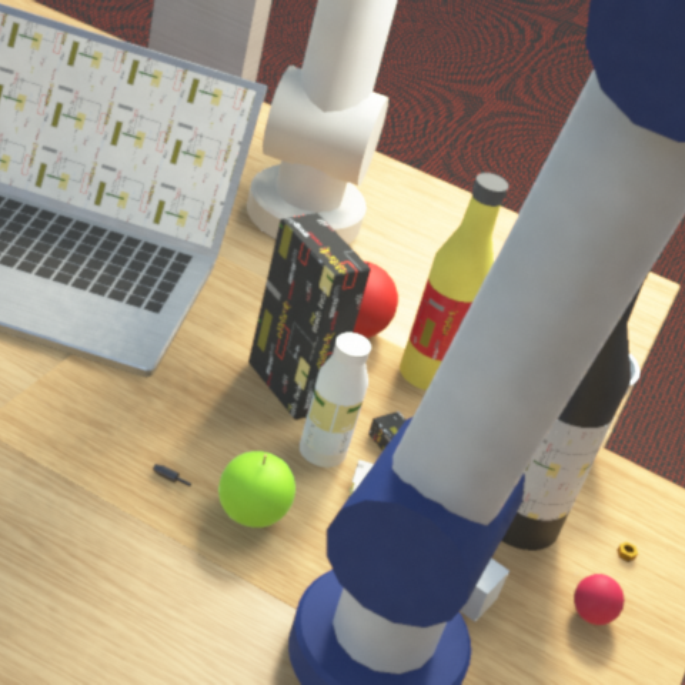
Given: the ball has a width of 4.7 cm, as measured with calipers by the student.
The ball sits 118.9 cm from the camera.
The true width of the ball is 4.7 cm.
